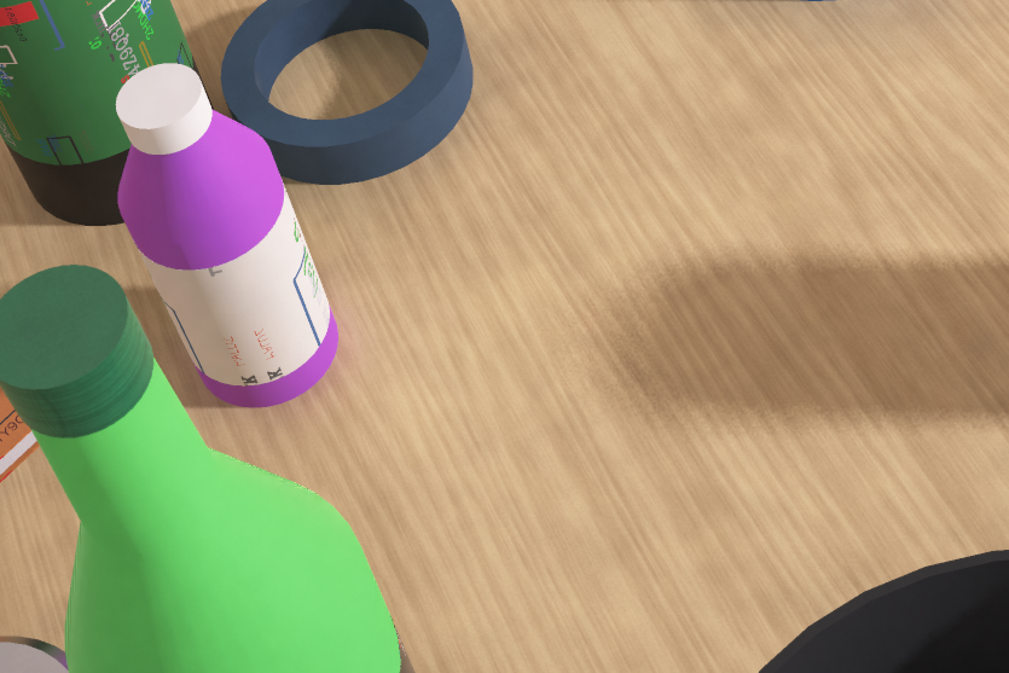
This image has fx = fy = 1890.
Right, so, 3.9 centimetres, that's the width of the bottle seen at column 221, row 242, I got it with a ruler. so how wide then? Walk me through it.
Actual size ≈ 3.9 cm (your figure)
Answer: 3.9 cm
